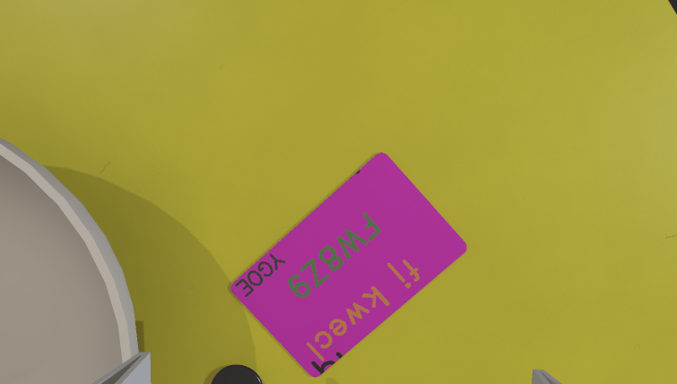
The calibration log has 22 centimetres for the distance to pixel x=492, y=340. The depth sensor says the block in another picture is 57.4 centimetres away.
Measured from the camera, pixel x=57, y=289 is 21.6 centimetres away.
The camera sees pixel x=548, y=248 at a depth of 21.5 centimetres.
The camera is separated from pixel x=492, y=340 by 22 centimetres.
